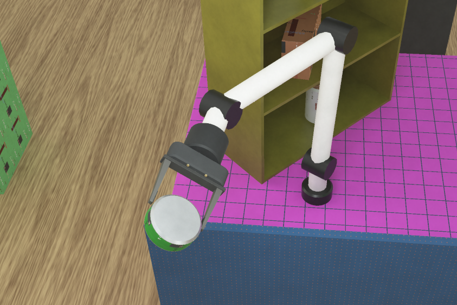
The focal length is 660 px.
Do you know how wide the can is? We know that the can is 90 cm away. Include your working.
Depth ≈ 90.0 cm (from the question)
Opposite edges: (153, 204), (191, 242)
Size in pixels = √((191 − 153)² + (242 − 204)²) = 54 px
Actual size = depth × size in pixels ÷ focal length = 90.0 × 54 ÷ 660 = 7.4 cm
